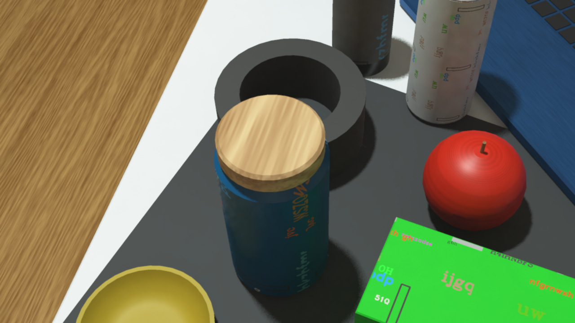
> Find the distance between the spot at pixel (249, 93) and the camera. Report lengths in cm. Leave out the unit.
58.8
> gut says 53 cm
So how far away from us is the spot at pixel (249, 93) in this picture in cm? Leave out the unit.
58.8
